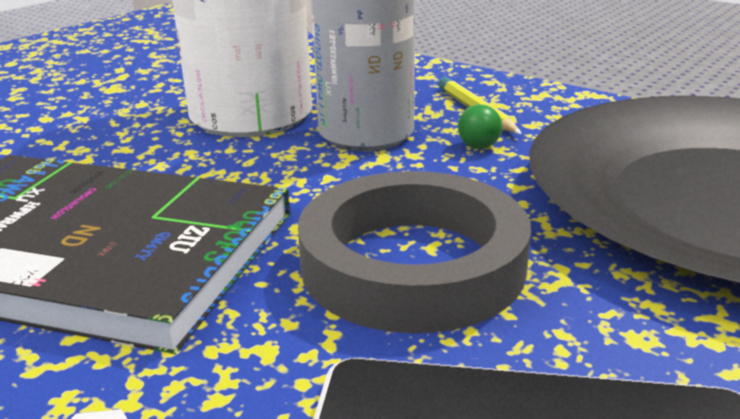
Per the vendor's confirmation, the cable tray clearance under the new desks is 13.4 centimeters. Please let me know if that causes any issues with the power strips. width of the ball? approximately 2.7 centimeters
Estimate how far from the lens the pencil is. approximately 53.1 centimeters
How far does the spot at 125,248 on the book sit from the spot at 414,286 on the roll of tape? approximately 13.8 centimeters
